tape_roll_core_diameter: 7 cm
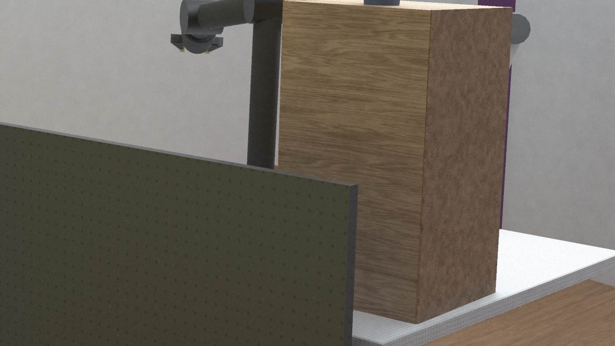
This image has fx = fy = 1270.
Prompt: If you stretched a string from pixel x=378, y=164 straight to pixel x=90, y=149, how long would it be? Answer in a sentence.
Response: The Euclidean distance from pixel x=378, y=164 to pixel x=90, y=149 measures 49 cm.

